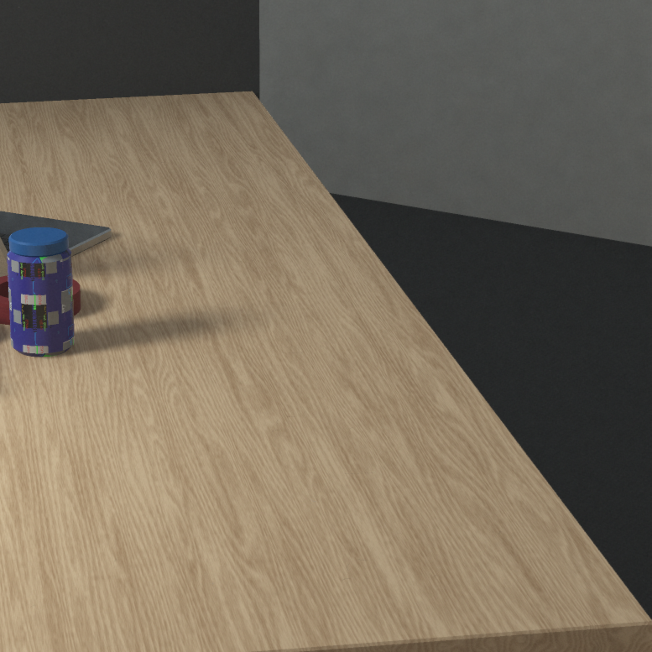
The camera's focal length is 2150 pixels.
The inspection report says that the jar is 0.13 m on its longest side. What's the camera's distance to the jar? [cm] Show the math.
True span = 13.0 cm (your figure)
Edges: (38, 227), (43, 355)
Span in pixels = √((43 − 38)² + (355 − 227)²) = 128 px
Distance from the camera = focal length × true span ÷ span in pixels = 2150 × 13.0 ÷ 128 = 218.4 cm
